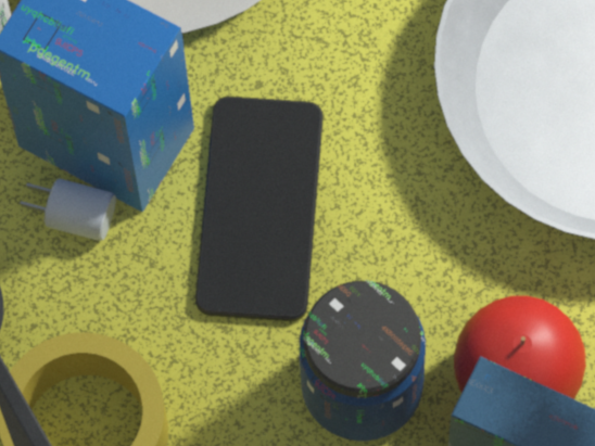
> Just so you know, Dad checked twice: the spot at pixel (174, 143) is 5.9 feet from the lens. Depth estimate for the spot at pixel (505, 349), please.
The camera is 5.6 feet from the spot at pixel (505, 349).
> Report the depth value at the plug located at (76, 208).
Depth: 5.9 feet.
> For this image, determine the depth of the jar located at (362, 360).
That's 5.5 feet.
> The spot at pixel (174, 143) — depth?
The stated value is 5.9 feet.
